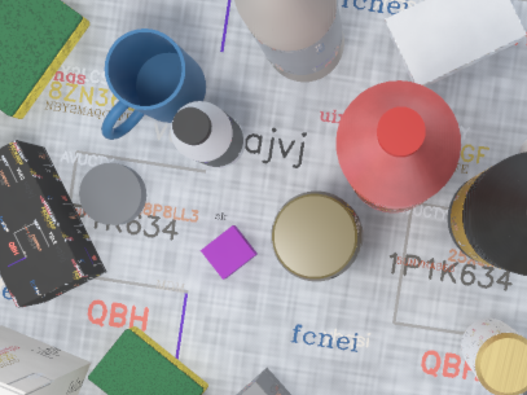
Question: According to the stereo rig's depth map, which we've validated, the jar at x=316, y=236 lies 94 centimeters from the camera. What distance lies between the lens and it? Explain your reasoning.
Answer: Distance ≈ 94.0 cm (as stated)
So the depth is 94.0 cm.
